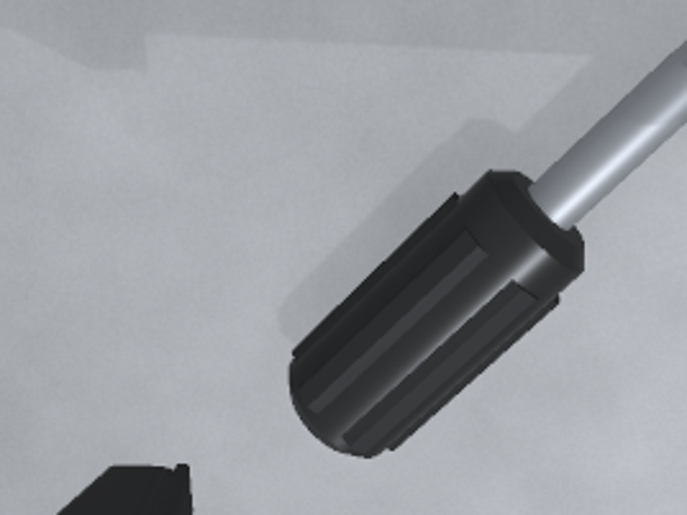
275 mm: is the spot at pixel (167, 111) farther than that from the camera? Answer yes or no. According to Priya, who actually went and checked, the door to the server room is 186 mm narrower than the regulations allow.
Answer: no
